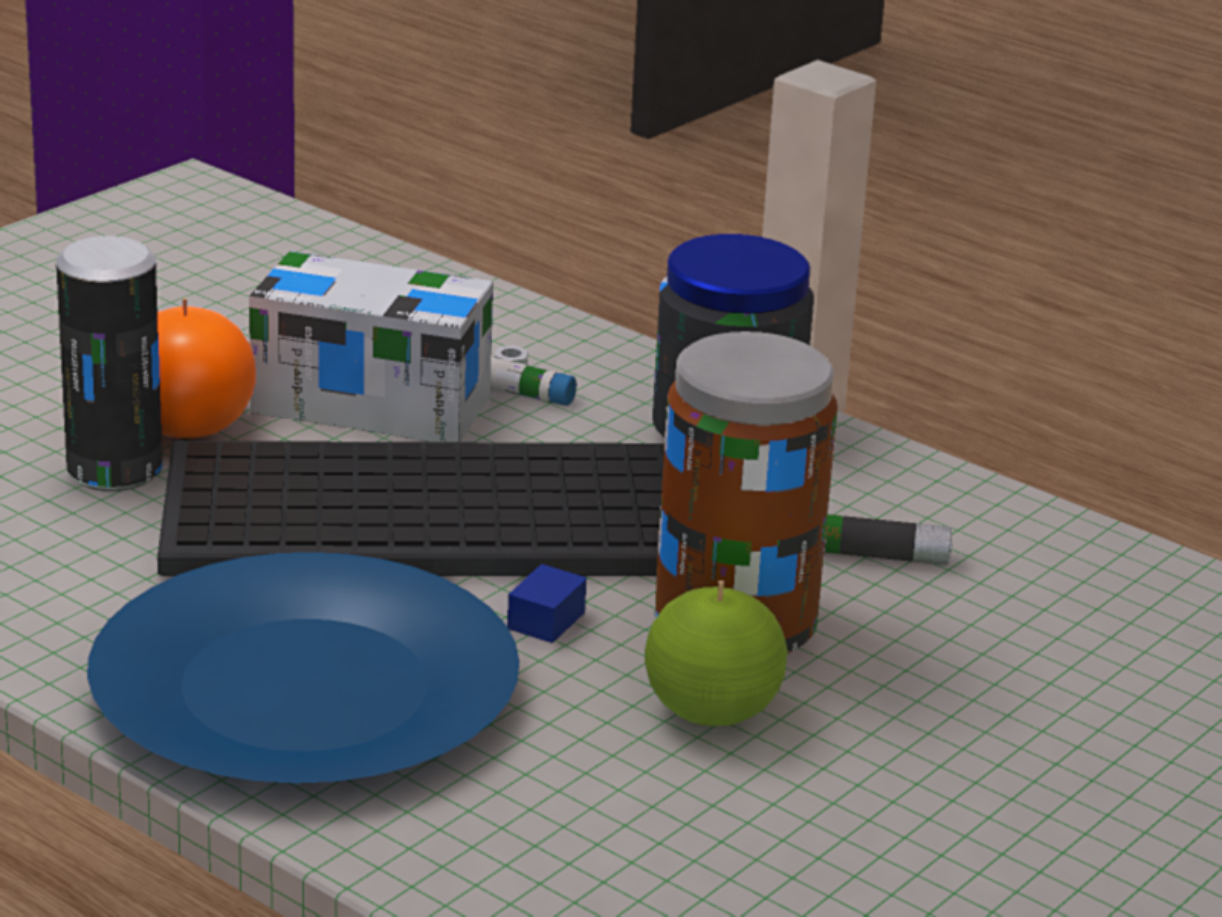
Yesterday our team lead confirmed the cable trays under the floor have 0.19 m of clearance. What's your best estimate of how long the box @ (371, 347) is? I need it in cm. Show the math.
Distance ≈ 163.1 cm
Opposite edges: (249, 330), (491, 365)
Apparent size = √((491 − 249)² + (365 − 330)²) = 245 px
Focal length ≈ 2810 px
Physical size = distance × apparent size / focal length = 163.1 × 245 / 2810 = 14.2 cm
